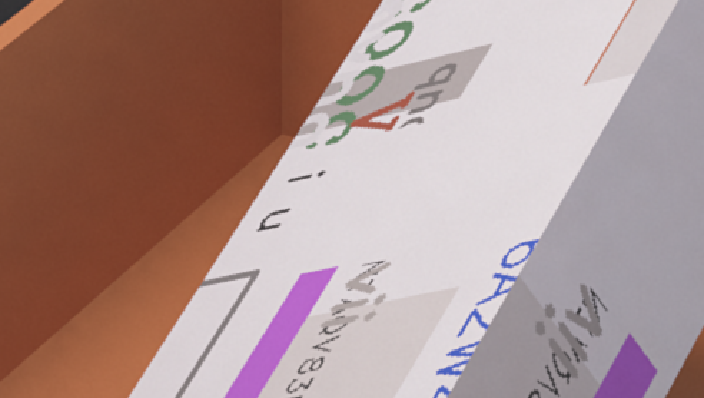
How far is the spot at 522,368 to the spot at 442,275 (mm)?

Around 27 mm.

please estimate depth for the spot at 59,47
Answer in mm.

It's roughly 916 mm from the lens.

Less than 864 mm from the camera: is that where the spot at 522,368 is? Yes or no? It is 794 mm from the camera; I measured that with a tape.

Yes

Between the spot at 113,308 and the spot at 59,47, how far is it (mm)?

It comes to 63 mm.

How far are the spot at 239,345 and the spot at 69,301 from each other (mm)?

It comes to 117 mm.

